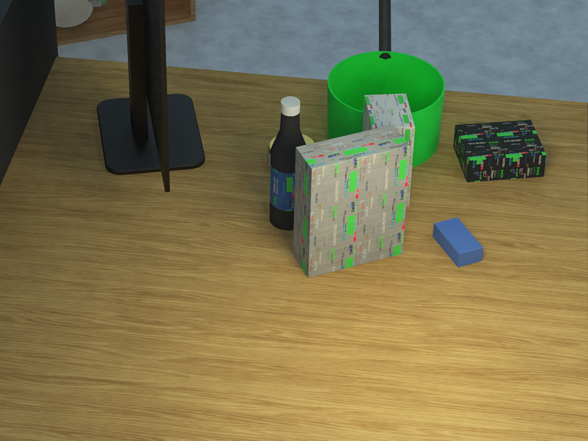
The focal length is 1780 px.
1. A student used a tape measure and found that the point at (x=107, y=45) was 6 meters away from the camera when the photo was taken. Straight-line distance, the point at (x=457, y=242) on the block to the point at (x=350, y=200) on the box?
0.26 meters
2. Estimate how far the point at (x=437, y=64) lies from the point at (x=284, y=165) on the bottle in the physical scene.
2.52 meters
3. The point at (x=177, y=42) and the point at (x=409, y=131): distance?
2.57 meters
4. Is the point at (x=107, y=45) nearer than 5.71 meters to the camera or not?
no
